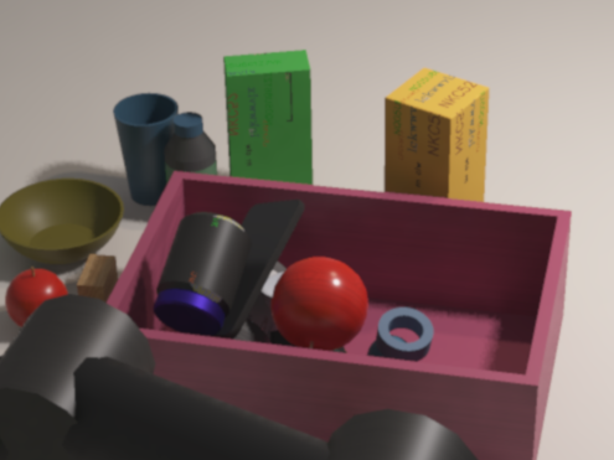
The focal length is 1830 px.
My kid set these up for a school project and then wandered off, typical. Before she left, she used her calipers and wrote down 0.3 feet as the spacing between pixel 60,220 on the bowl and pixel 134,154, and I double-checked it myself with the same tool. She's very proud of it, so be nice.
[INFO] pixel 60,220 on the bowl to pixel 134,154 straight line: 0.3 feet
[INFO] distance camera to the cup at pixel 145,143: 5.4 feet
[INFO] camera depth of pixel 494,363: 4.9 feet
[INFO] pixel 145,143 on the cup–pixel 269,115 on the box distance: 0.4 feet
